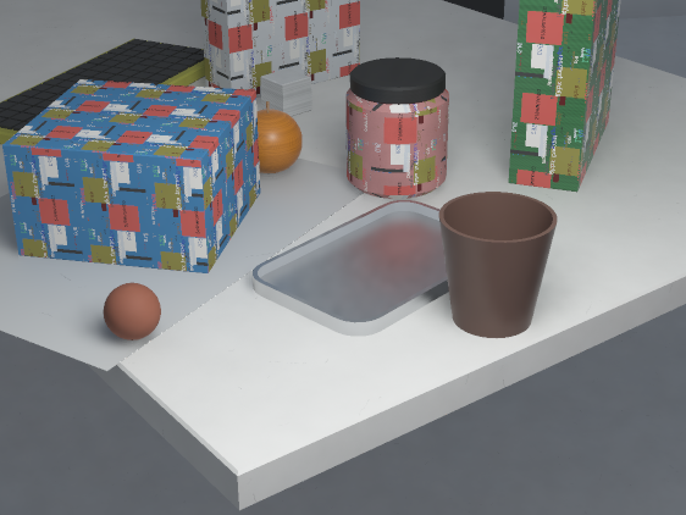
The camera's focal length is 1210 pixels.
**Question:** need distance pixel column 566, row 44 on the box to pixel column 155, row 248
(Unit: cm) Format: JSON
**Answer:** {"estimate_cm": 37.5}

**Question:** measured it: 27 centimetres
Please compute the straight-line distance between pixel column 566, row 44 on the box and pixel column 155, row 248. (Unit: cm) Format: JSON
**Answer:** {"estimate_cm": 27}

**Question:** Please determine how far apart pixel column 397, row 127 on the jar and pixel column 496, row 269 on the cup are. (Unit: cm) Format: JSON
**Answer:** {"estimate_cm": 17.2}

